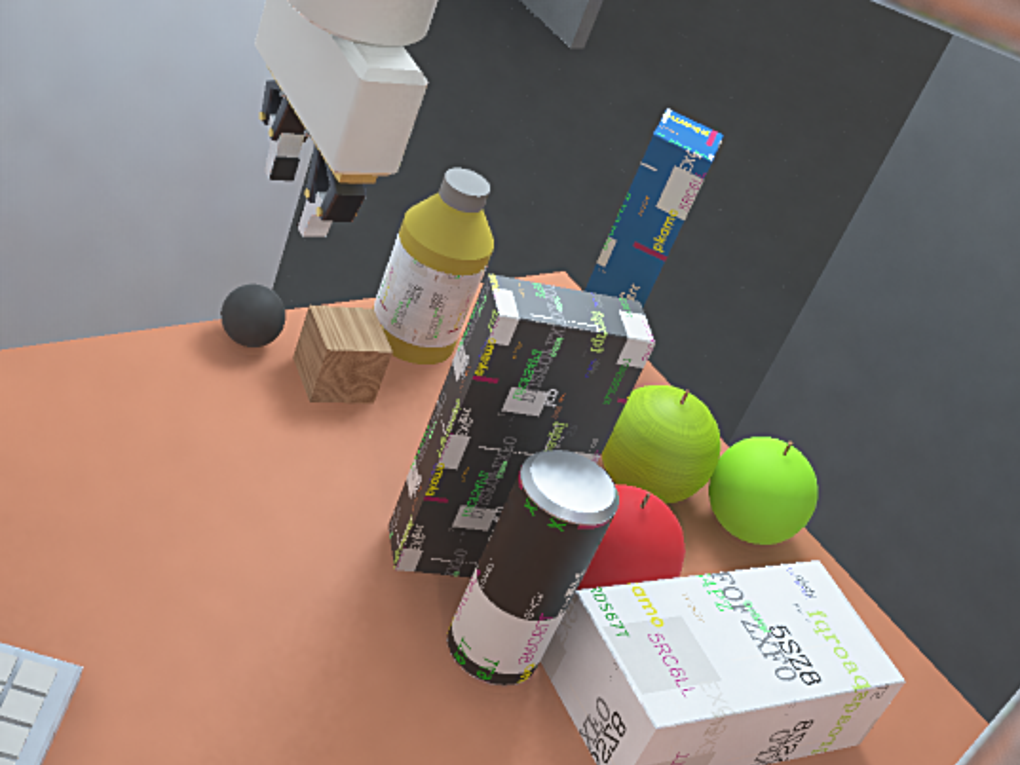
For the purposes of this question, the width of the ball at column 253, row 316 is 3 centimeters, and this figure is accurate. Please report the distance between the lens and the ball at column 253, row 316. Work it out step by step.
True size ≈ 3.0 cm (as stated)
Endpoints: (221, 316), (283, 316)
Size in pixels = 283 − 221 = 62 px
Focal length ≈ 1580 px
Depth = focal length × true size / size in pixels = 1580 × 3.0 / 62 = 76.5 cm
